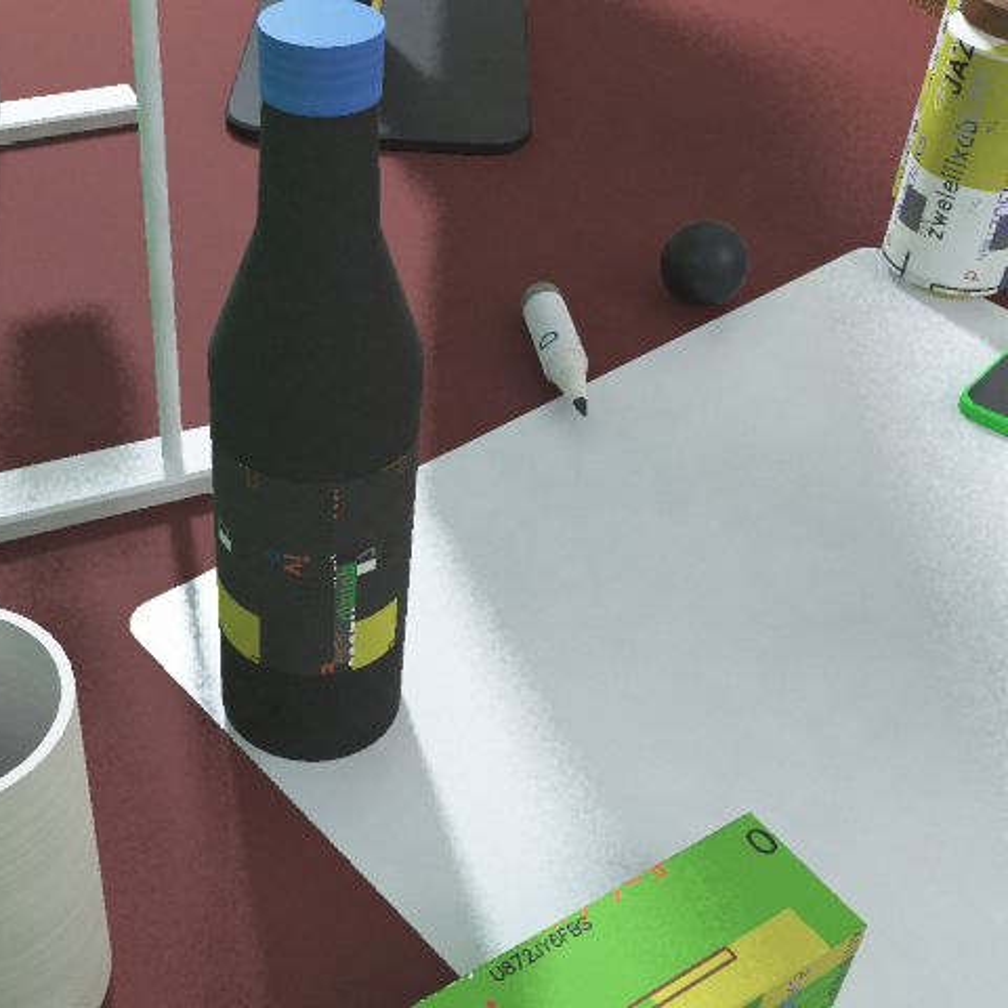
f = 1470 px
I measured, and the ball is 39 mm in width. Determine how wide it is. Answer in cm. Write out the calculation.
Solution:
Physical size = 3.9 cm (from the question)
No estimate is needed, so the answer is 3.9 cm.
